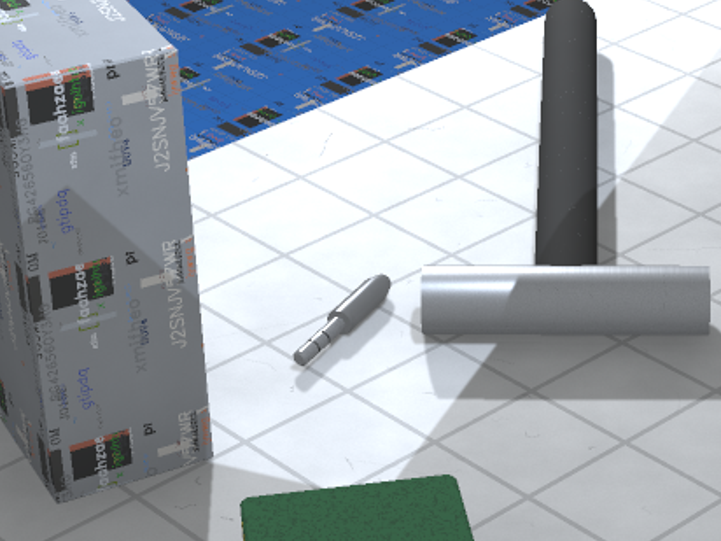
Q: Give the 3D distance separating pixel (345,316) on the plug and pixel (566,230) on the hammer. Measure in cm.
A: 9.5 cm
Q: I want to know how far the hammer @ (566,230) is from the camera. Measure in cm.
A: 98.1 cm
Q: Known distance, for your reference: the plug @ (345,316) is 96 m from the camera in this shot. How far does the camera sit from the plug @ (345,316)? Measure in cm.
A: Roughly 96.3 cm. The 96 m figure must have the wrong number or unit.
